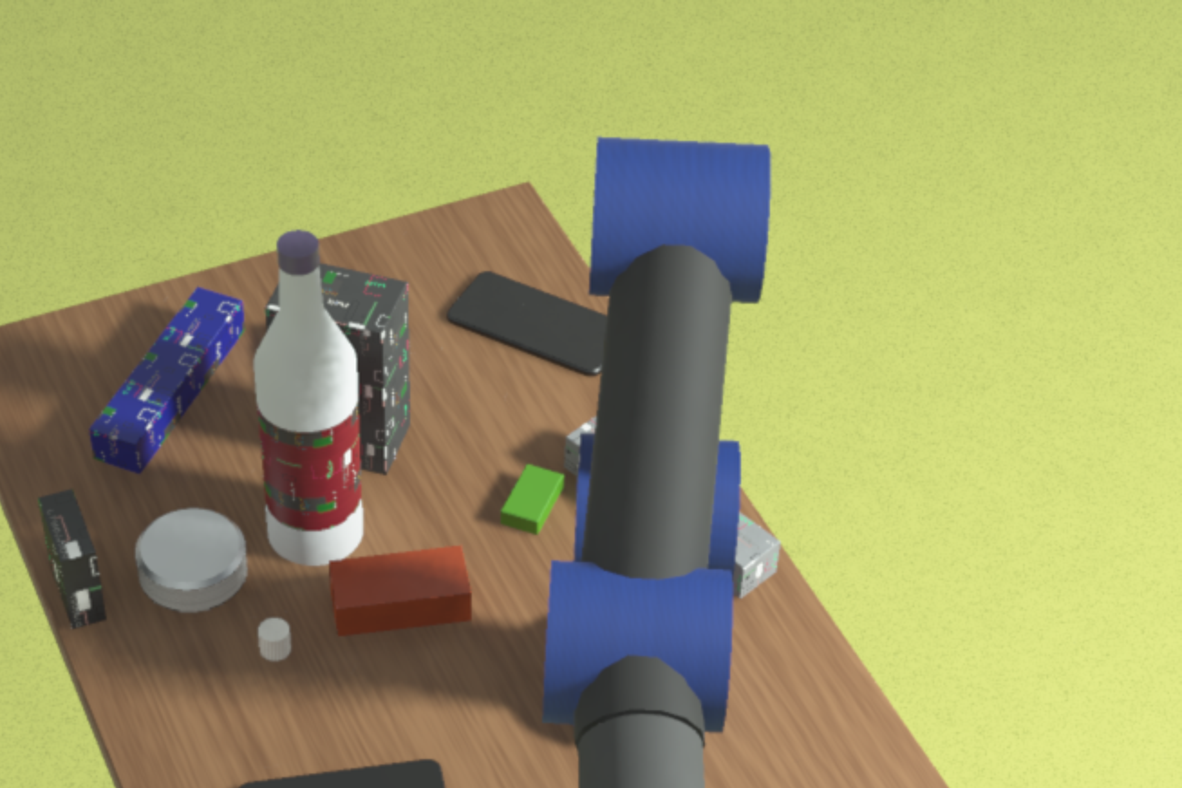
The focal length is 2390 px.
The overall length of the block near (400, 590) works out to 10 centimetres.
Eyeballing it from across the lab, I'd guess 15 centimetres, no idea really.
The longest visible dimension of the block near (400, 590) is 10 centimetres.
